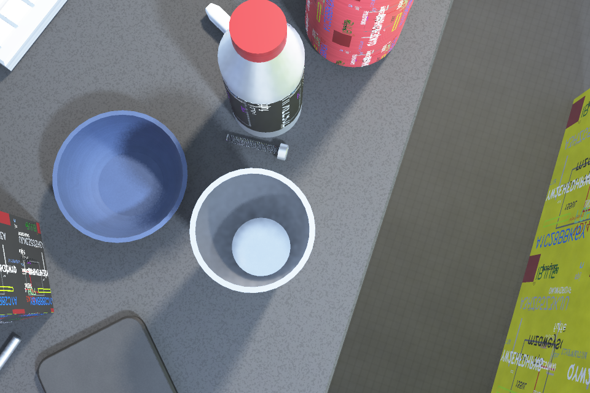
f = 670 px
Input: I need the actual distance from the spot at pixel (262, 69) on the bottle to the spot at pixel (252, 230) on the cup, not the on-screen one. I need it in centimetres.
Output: roughly 13.5 cm
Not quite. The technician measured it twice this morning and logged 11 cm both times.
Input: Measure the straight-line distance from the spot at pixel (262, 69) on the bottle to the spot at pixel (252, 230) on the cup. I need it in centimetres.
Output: 11 cm
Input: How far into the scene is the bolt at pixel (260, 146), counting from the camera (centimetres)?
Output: roughly 37.9 cm
